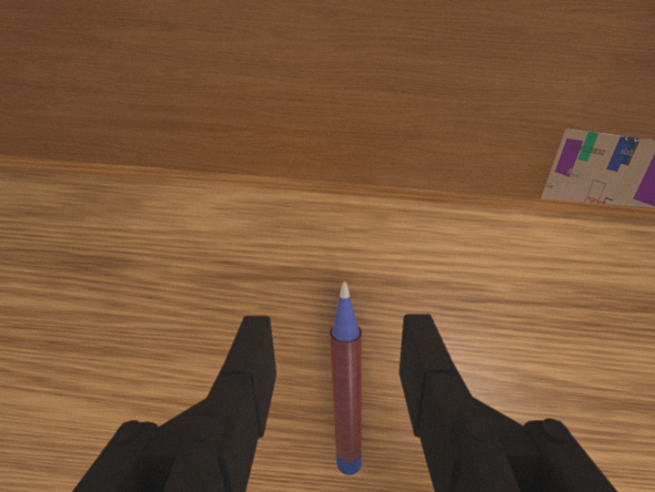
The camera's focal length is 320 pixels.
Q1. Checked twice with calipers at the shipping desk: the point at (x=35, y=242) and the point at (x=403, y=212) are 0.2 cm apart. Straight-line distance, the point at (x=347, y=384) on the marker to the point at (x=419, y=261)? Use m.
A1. I'd say 0.08 metres.

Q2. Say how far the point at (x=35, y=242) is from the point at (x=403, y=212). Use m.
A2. It looks closer to 0.2 metres, so I'd double-check that 0.2 cm.

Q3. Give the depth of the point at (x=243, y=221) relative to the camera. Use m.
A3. Maybe 0.16 metres.

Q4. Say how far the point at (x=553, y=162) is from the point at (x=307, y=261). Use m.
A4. Just about 1.09 metres.

